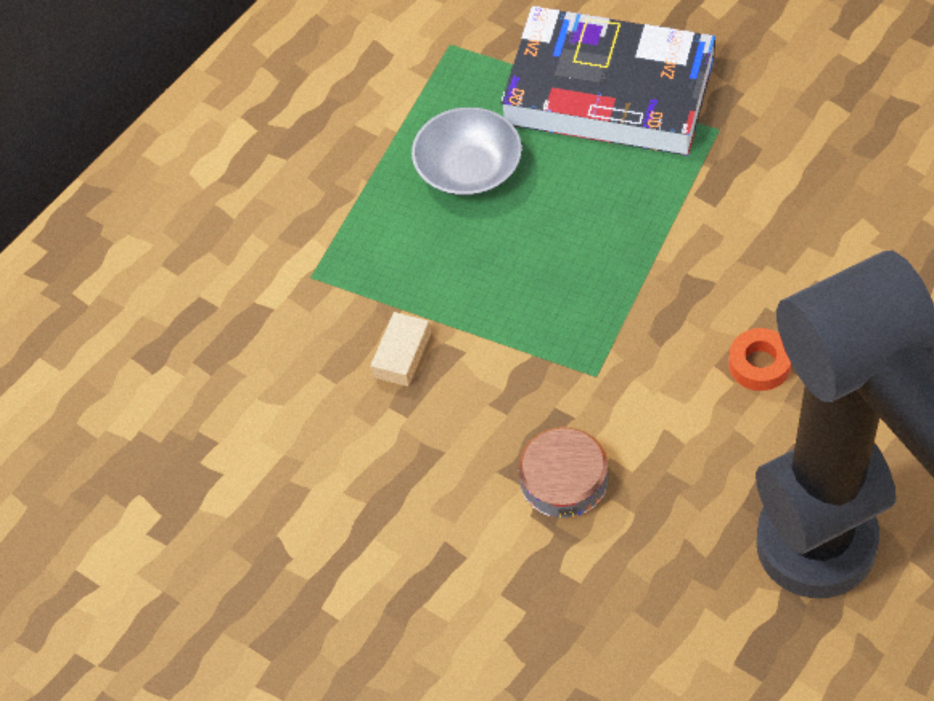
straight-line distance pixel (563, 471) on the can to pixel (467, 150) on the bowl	0.43 metres
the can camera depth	1.84 metres
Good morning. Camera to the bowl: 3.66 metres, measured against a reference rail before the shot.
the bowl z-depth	3.66 metres
